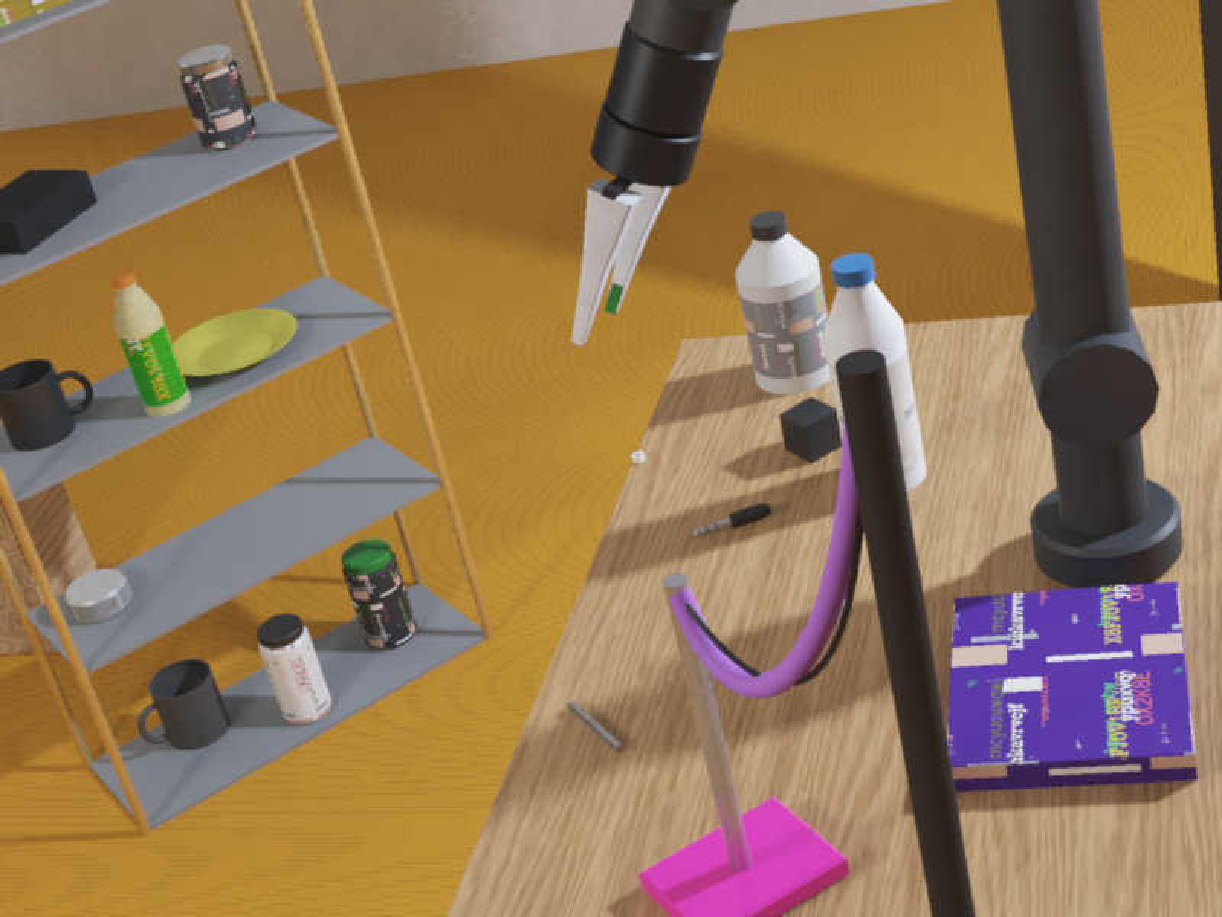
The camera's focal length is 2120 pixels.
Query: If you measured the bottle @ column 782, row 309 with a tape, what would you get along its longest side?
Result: 15 cm
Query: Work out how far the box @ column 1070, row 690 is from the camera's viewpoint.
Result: 134 cm
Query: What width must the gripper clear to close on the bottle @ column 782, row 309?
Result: 7 cm
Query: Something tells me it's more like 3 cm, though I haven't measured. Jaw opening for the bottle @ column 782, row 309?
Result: 7 cm
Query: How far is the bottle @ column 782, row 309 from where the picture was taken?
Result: 174 cm
